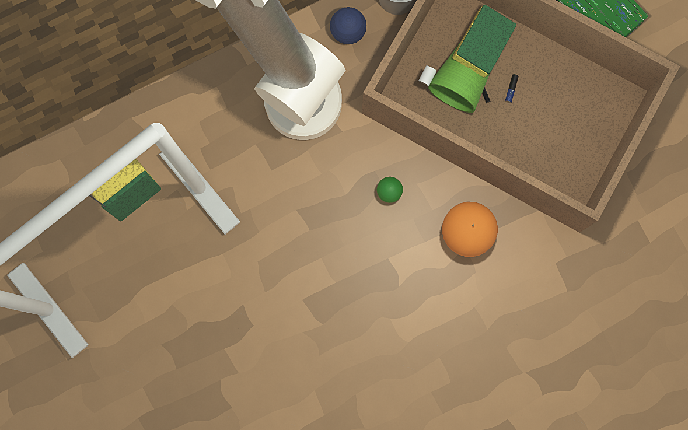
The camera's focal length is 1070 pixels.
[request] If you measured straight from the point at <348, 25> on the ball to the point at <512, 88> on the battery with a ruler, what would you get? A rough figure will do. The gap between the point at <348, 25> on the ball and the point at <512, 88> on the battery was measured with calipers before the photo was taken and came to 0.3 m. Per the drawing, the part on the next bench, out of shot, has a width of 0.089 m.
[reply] 0.3 m
